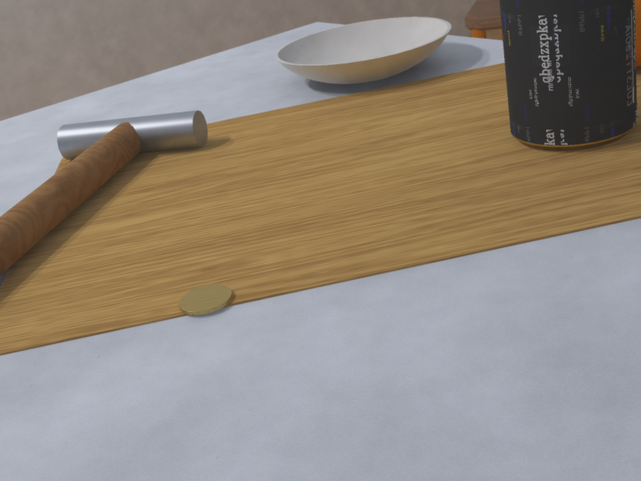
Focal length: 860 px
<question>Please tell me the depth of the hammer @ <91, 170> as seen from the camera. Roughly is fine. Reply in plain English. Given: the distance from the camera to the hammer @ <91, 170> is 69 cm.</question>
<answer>Depth: 69 cm.</answer>
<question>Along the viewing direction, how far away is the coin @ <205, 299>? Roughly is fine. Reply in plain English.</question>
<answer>It's 50 cm away.</answer>
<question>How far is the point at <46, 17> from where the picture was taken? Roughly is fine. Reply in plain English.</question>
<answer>345 cm from the camera.</answer>
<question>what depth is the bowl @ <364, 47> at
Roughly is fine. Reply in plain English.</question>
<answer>The camera is 97 cm from the bowl @ <364, 47>.</answer>
